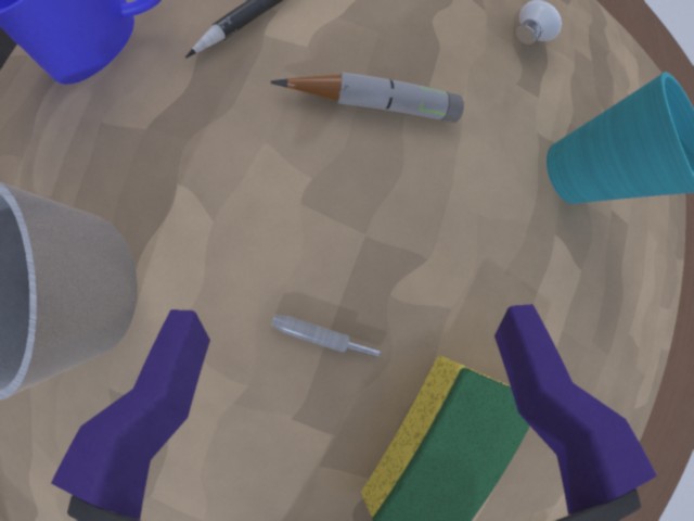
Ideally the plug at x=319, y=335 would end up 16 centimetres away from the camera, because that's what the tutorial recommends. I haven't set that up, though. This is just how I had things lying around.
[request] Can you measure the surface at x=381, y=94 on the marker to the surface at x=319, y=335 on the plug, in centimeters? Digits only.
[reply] 12.4
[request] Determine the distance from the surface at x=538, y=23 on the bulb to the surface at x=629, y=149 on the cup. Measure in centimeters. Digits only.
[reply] 13.2
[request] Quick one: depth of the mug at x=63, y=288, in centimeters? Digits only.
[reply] 7.9
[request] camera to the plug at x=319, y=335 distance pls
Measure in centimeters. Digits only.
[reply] 14.9
